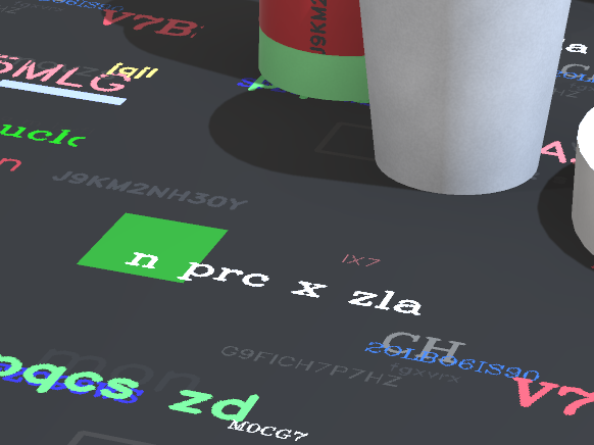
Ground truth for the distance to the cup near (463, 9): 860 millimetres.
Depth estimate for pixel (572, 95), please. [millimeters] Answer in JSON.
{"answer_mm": 990}
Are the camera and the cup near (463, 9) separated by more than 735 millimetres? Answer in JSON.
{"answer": true}
